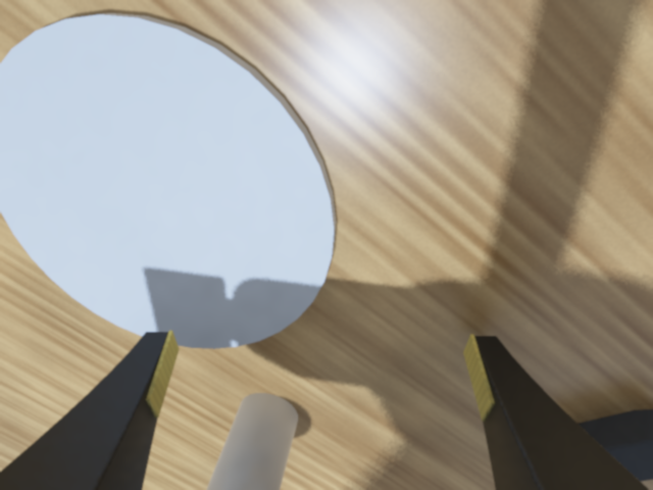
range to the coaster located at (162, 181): 11.8 centimetres
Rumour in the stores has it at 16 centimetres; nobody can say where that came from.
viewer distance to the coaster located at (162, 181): 11.8 centimetres
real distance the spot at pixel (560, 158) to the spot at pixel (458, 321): 5.5 centimetres
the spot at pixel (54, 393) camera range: 19.1 centimetres
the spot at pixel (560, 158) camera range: 10.1 centimetres
